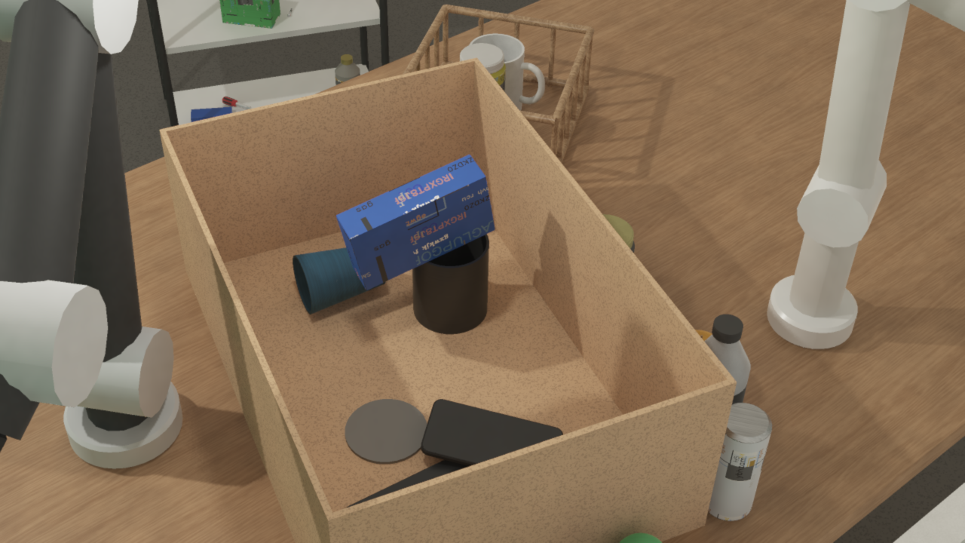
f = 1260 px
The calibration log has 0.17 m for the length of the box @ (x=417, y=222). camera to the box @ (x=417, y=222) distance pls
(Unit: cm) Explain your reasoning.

Physical size ≈ 17.0 cm (given)
Edges: (348, 254), (487, 190)
Size in pixels = sqrt((487 - 348)^2 + (254 - 190)^2) = 153 px
Distance from the camera = focal length * physical size / size in pixels = 1260 * 17.0 / 153 = 140.0 cm
